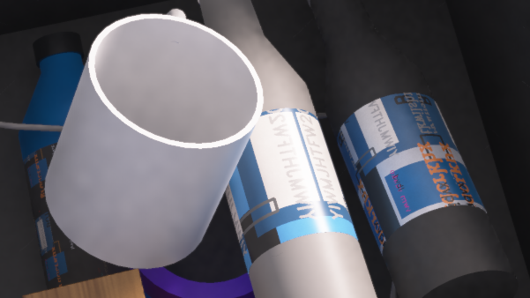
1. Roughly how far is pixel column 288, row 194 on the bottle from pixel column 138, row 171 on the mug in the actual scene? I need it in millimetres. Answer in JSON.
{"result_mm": 88}
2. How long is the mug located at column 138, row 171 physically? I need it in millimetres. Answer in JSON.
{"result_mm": 131}
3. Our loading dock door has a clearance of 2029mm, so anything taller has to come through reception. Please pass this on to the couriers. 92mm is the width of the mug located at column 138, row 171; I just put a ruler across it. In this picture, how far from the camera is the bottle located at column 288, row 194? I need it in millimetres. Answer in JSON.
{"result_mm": 848}
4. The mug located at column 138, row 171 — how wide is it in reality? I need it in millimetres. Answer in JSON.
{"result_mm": 92}
